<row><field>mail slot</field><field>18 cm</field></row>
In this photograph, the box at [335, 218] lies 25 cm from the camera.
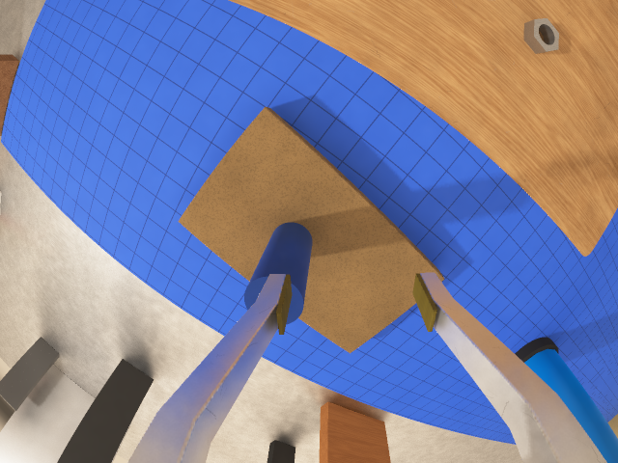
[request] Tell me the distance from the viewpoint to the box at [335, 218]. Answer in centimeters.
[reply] 25 cm
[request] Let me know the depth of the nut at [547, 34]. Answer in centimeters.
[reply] around 17.2 cm
